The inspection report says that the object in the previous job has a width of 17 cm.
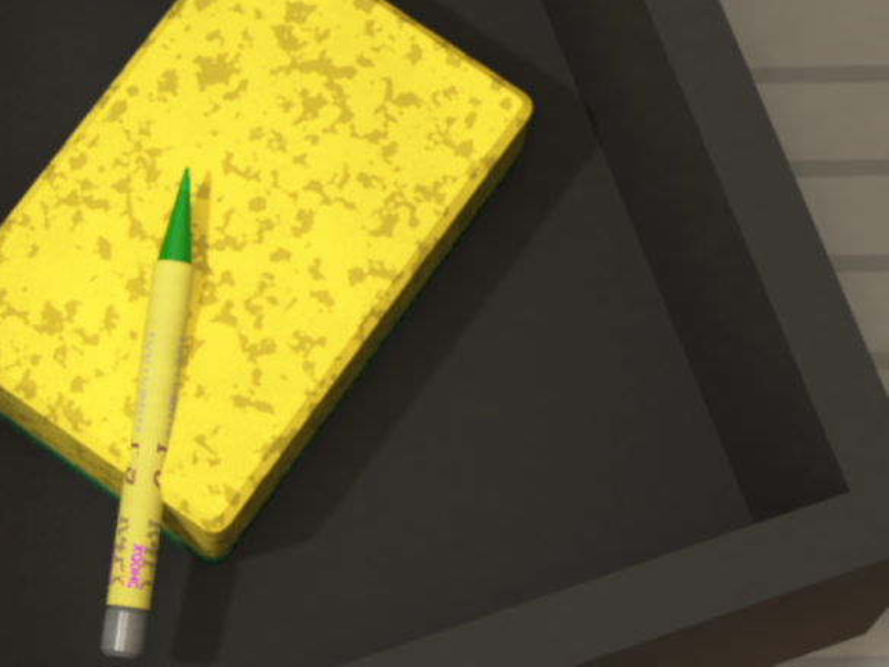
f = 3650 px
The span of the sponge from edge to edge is 6.9 cm.
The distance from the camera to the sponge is 66 cm.
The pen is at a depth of 64.5 cm.
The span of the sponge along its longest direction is 10.4 cm.
